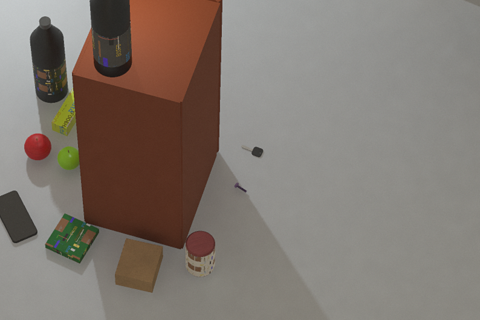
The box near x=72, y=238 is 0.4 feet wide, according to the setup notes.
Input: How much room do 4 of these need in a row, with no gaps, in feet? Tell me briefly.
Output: That would be 1.6 feet.
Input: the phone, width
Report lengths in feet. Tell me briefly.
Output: Edge to edge, the phone spans 0.3 feet.
